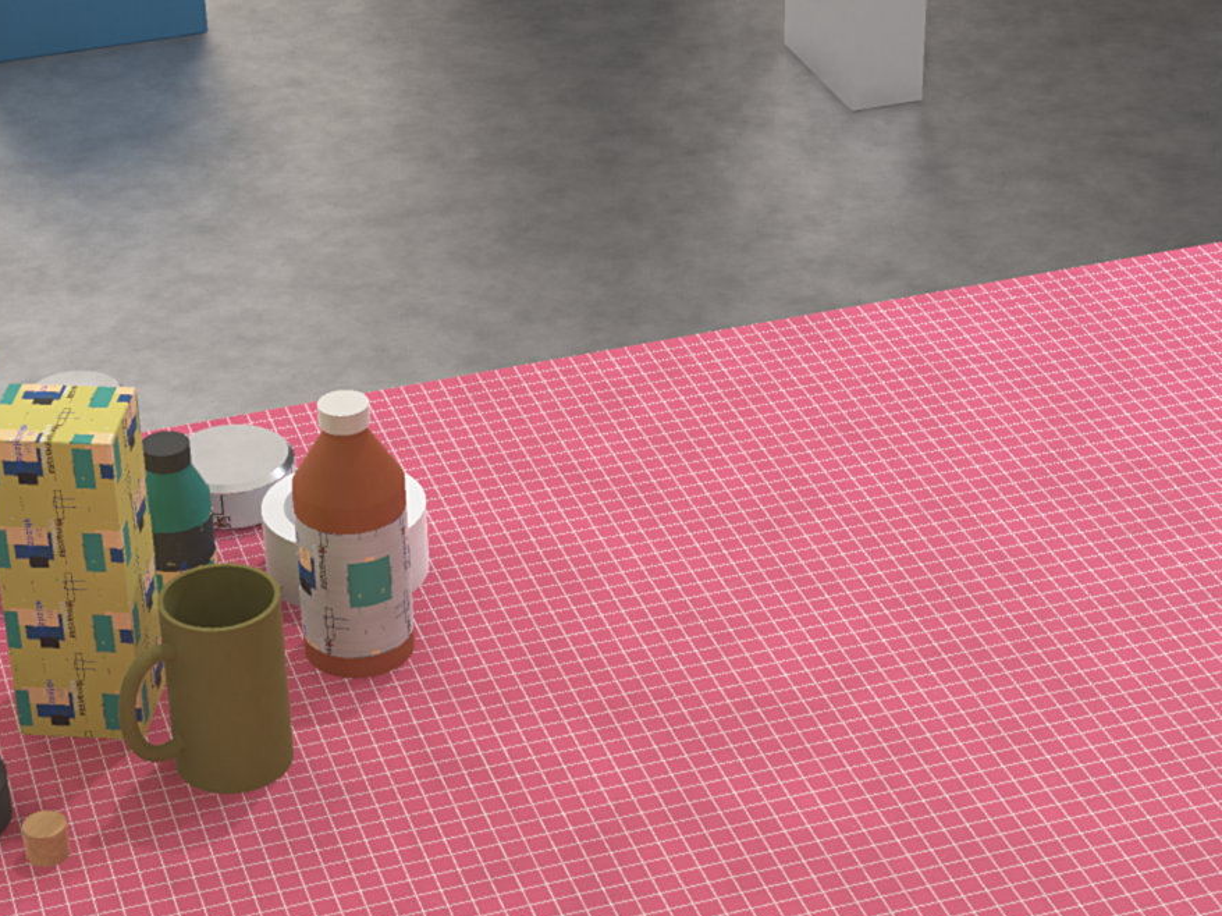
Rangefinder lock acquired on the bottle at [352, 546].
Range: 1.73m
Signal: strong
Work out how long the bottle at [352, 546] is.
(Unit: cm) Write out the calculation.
Depth ~ 173.0 cm (given)
Edges: (341, 390), (363, 677)
Size in pixels = sqrt((363 - 341)**2 + (677 - 390)**2) = 288 px
Focal length ~ 2930 px
Real size = depth * size in pixels / focal length = 173.0 * 288 / 2930 = 17.0 cm
